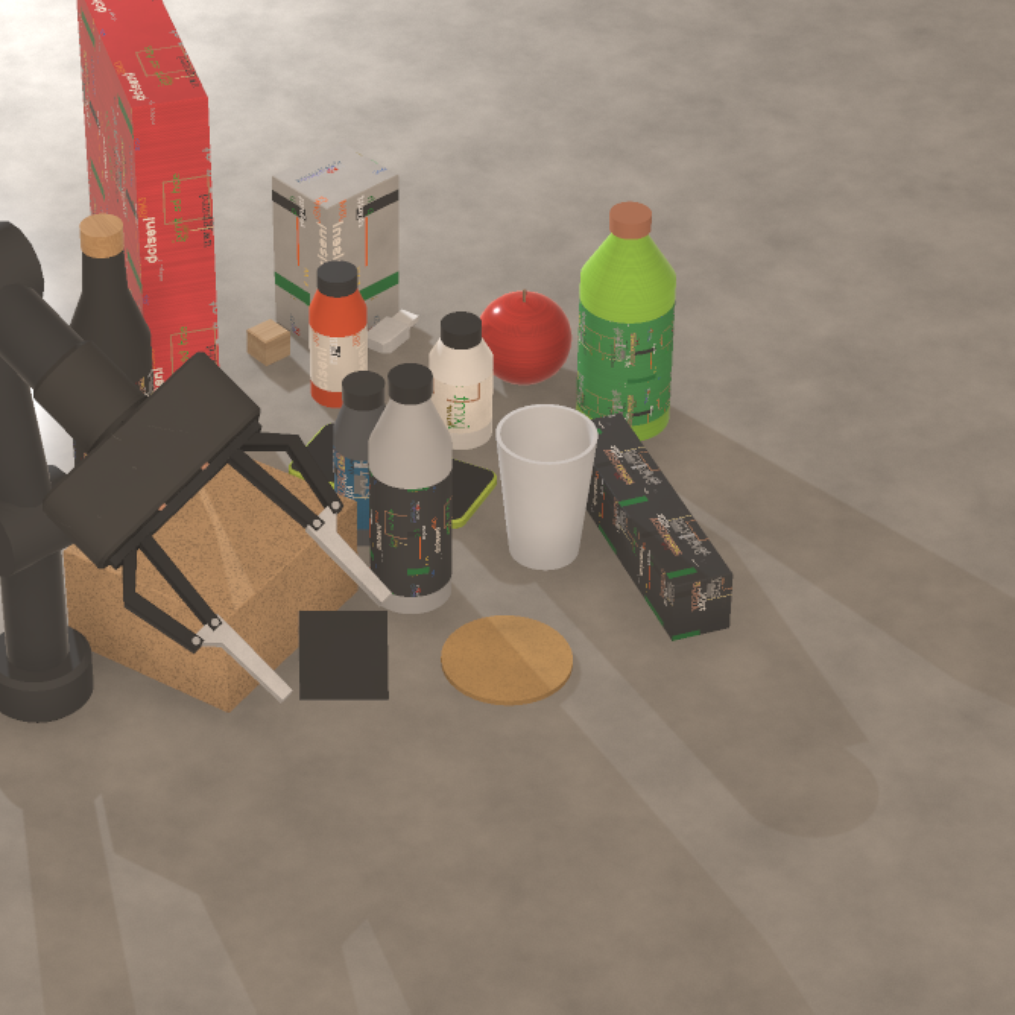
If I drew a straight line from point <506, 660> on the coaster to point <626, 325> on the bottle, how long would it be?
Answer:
My estimate is 0.9 ft.
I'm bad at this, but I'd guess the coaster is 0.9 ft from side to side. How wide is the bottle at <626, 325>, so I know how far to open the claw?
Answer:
Somewhere near 0.2 ft.
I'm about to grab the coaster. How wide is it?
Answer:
I'd say 0.3 ft.
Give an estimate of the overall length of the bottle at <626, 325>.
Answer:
It's 0.5 ft long.
